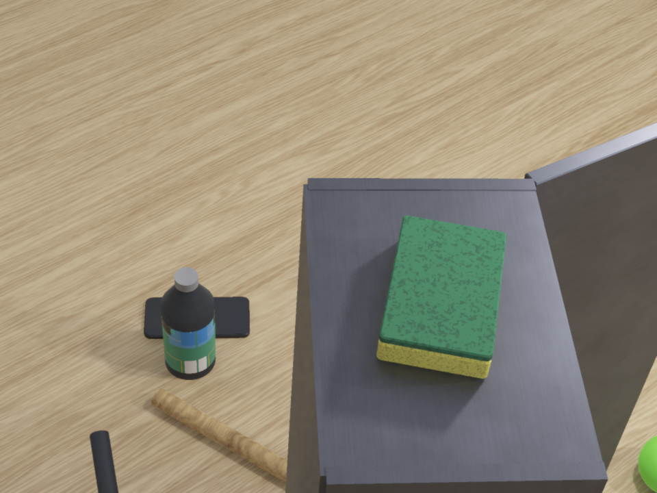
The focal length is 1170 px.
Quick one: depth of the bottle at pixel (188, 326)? 1.47 m
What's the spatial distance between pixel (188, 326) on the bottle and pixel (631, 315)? 0.586 m
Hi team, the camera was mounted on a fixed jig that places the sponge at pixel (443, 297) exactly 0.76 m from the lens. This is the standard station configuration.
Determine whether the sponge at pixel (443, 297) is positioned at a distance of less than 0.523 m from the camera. no
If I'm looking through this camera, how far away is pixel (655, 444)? 1.459 m
